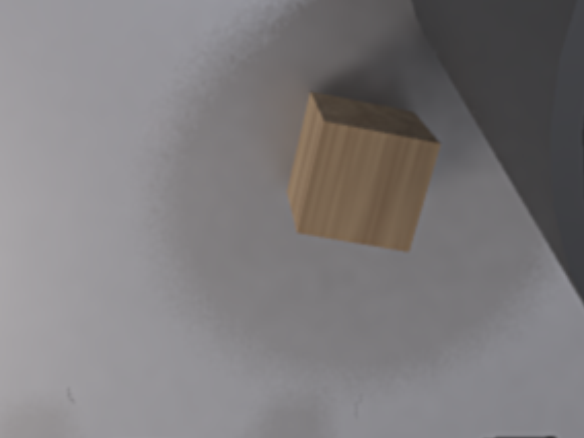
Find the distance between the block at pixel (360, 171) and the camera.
Maybe 17 centimeters.
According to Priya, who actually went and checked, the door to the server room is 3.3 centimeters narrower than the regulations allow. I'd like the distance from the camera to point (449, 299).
Around 21 centimeters.
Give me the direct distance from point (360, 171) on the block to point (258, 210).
Looks like 3.5 centimeters.
